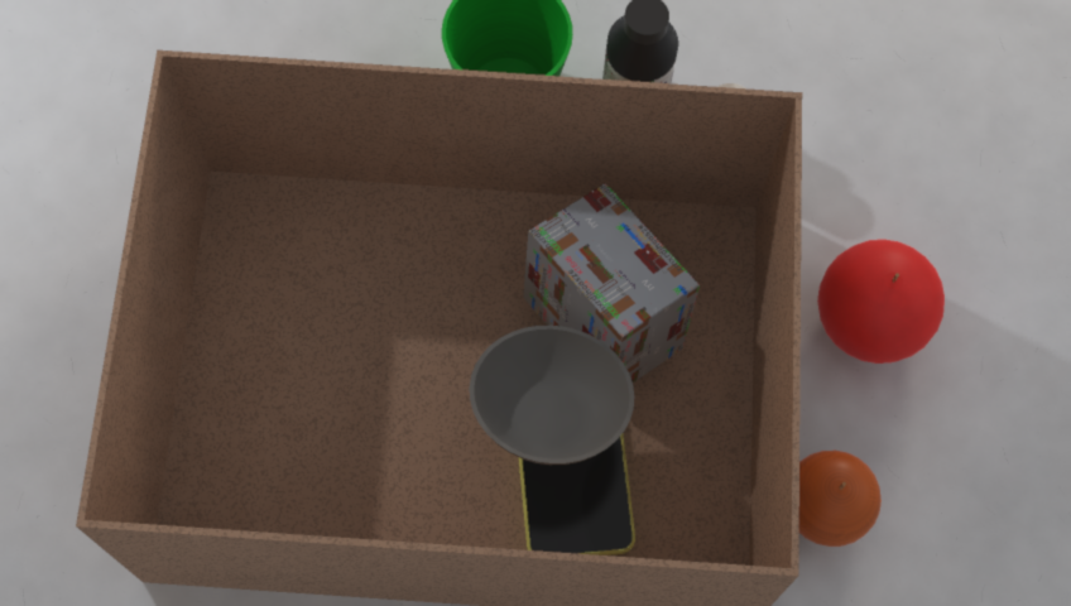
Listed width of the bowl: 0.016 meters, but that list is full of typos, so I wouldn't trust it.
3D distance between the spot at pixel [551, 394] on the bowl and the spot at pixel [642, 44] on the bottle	0.245 meters
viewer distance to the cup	1.143 meters
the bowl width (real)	0.102 meters
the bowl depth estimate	1.014 meters
